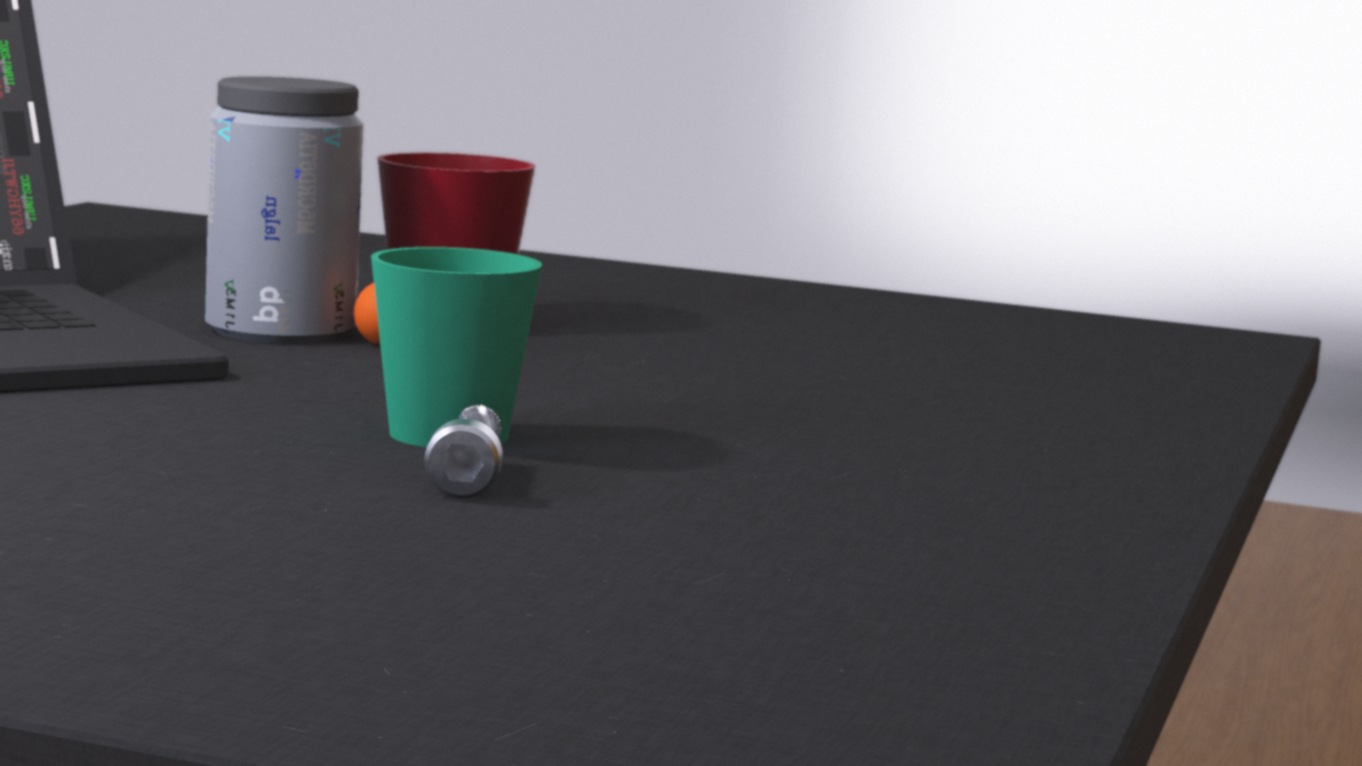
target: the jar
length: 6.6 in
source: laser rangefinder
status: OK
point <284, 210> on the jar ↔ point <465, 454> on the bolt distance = 15.5 in.
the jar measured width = 3.7 in.
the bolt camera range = 46.9 in.
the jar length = 6.6 in.
